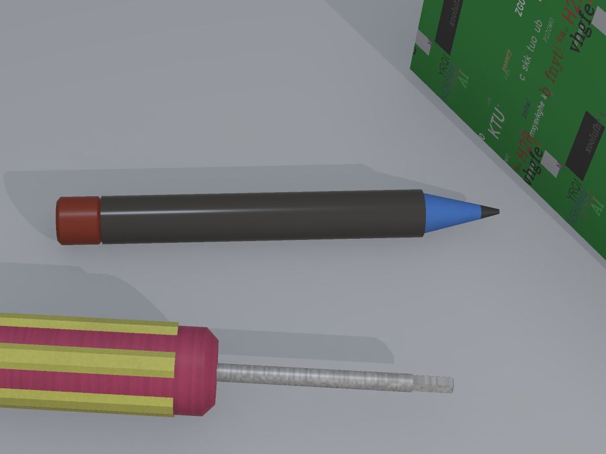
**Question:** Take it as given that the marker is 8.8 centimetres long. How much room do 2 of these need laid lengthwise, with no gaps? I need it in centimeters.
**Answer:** 17.6 centimetres

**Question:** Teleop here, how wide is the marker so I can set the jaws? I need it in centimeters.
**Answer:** 0.9 centimetres

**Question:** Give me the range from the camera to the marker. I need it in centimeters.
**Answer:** 24.5 centimetres

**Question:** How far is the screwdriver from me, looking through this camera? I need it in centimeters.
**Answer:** 21.7 centimetres

